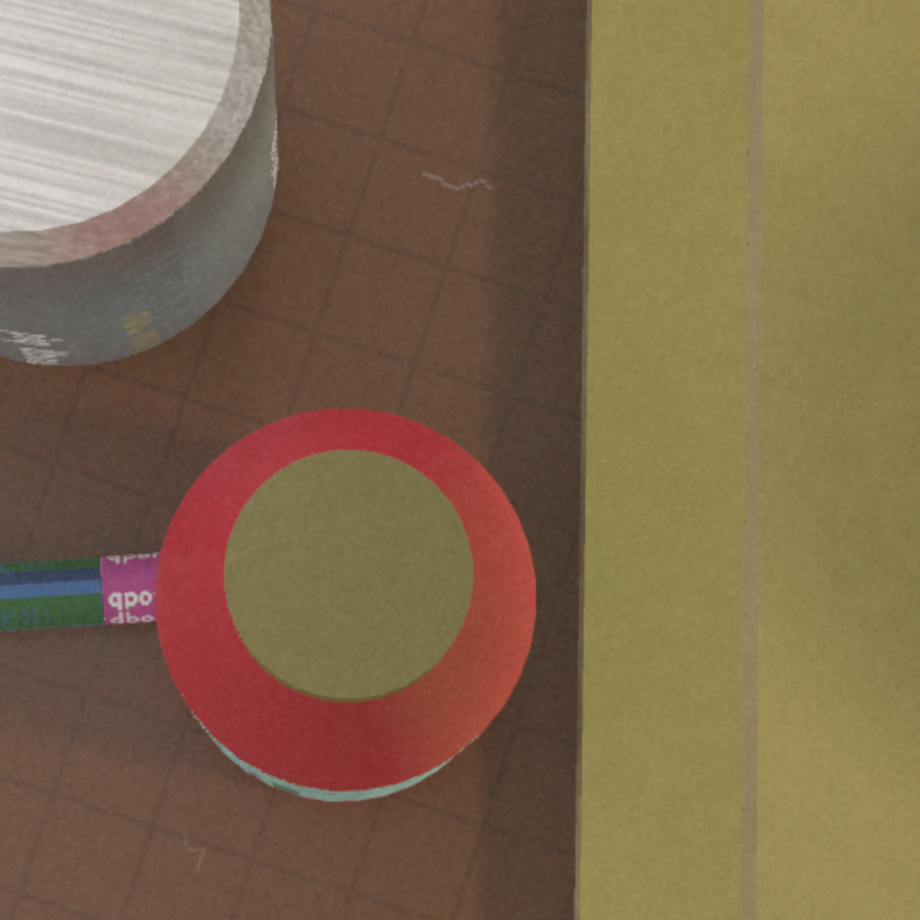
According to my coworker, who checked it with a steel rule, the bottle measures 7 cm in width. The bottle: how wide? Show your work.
Physical span = 7.0 cm (as stated)
Answer: 7.0 cm
